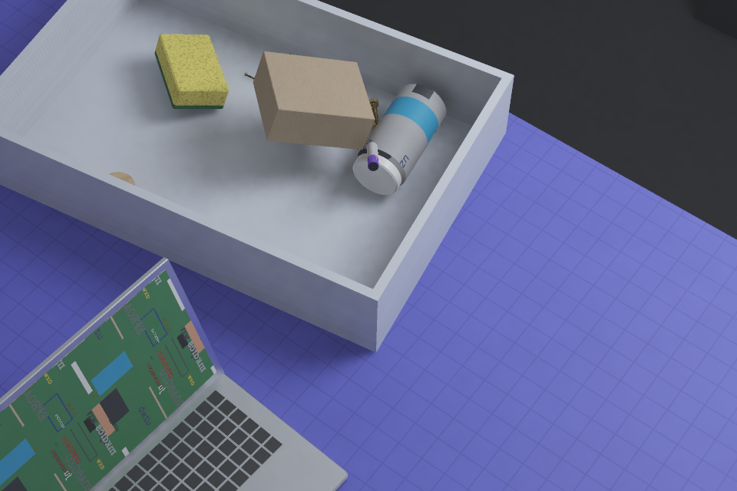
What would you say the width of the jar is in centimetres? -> 7 cm
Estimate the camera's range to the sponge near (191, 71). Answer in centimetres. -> 195 cm
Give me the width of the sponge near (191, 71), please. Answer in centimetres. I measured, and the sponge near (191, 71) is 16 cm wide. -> 16 cm
